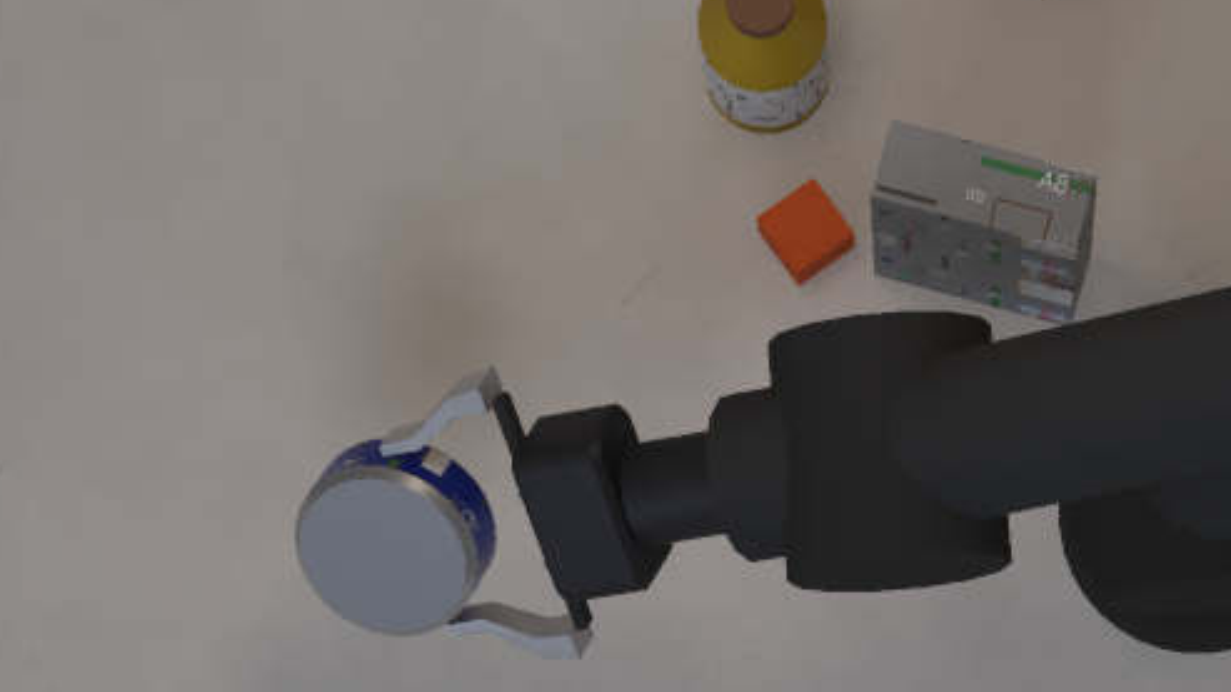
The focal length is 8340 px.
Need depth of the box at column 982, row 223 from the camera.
12.1 ft
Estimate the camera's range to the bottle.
12.3 ft
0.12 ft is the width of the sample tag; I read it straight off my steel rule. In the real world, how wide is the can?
0.3 ft
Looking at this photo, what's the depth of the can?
12 ft
